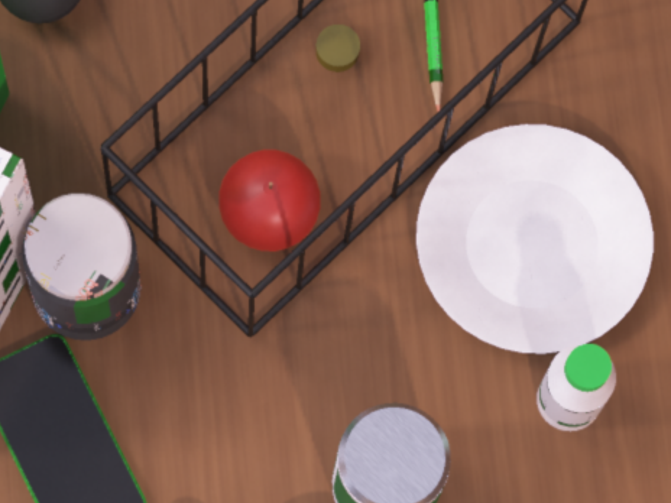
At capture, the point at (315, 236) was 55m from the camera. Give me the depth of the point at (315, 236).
55m can't be right. It looks like about 1.89m.
